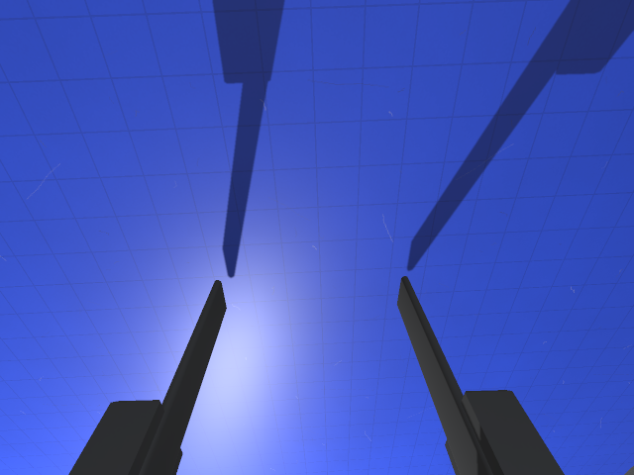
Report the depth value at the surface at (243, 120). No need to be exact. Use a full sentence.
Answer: The surface at (243, 120) has a depth from the camera of 11 cm.
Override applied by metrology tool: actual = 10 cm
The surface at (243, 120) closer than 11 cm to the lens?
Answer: yes
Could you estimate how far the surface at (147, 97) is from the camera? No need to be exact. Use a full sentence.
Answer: The distance from the camera to the surface at (147, 97) is 10 cm.
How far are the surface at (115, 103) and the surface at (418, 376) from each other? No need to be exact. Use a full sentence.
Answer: Measured in 3D, the distance from the surface at (115, 103) to the surface at (418, 376) is 19 cm.
